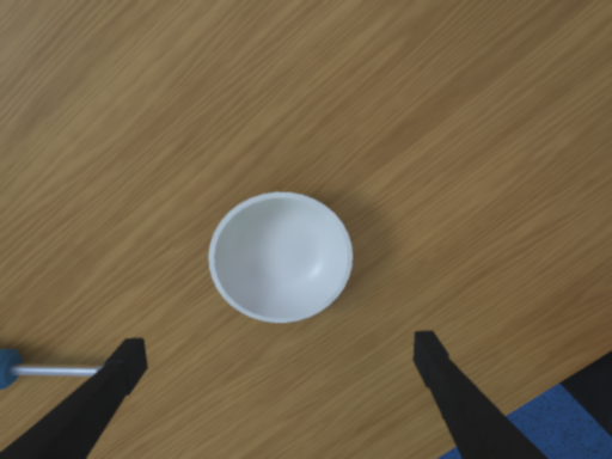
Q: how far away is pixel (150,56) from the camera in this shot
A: Roughly 19.6 cm
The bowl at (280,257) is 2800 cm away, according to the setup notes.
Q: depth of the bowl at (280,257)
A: That 2800 cm doesn't fit this picture. I'd estimate 23.7 cm.
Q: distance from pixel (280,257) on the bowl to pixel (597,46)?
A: Roughly 21.5 cm
